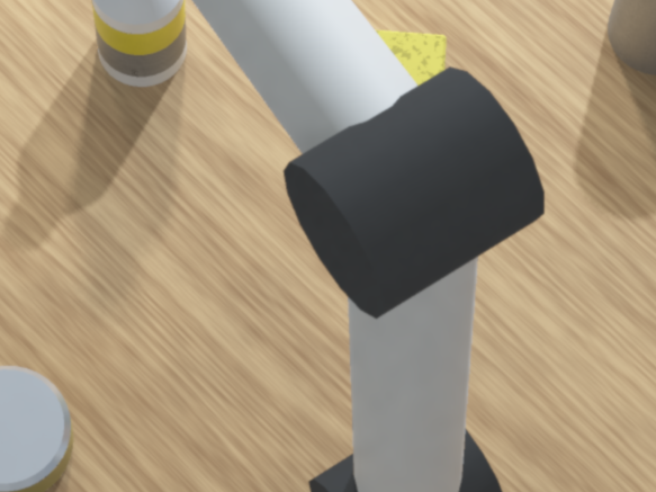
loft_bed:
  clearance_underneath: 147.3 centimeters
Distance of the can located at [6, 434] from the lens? ~148.1 centimeters
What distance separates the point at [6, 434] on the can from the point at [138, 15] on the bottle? ~28.8 centimeters
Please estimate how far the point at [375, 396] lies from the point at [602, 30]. ~56.6 centimeters
